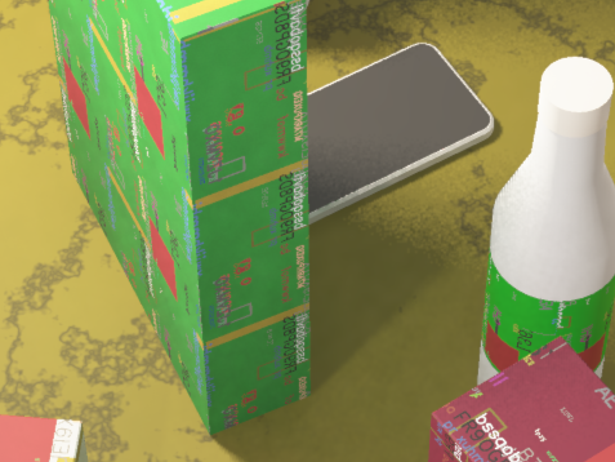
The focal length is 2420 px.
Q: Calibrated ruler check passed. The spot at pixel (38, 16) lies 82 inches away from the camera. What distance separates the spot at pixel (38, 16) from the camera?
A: 82 inches
